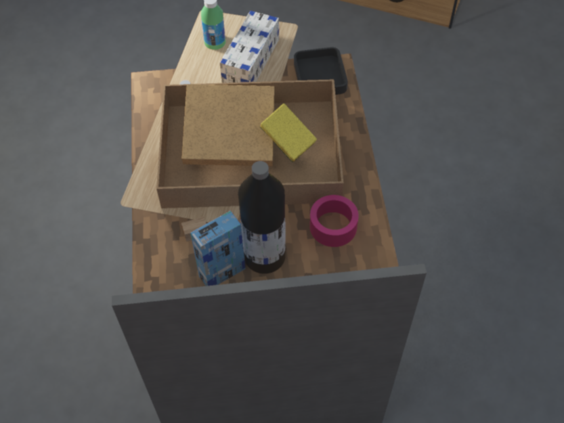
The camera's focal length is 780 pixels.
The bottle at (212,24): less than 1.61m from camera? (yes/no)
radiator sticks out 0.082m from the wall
No
